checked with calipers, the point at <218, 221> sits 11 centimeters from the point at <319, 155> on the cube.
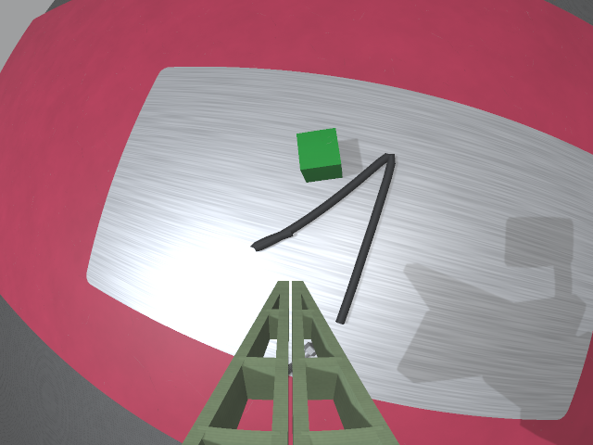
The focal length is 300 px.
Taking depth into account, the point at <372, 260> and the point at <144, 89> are 33.6 centimeters apart.
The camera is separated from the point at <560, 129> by 22.2 centimeters.
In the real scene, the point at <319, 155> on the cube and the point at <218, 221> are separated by 11 centimeters, point to point.
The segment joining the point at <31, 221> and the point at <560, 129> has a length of 69.9 centimeters.
